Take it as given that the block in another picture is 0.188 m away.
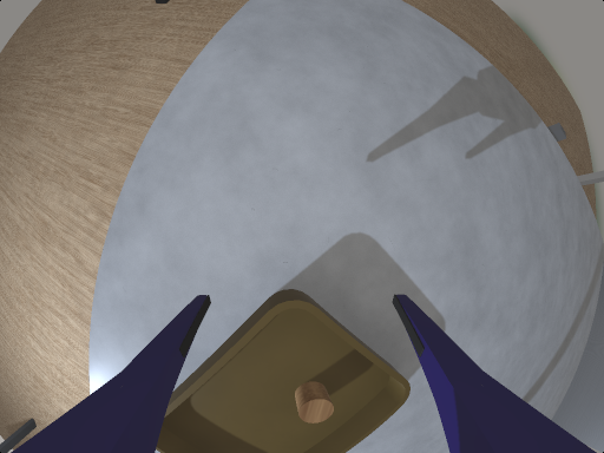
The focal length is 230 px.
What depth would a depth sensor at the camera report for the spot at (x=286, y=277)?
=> The camera is 0.188 m from the spot at (x=286, y=277).
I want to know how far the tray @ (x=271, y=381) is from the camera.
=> The depth is 0.179 m.
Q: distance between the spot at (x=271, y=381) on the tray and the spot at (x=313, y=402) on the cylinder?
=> That's roughly 0.044 m.
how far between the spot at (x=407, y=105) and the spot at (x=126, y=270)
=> Around 0.326 m, point to point.
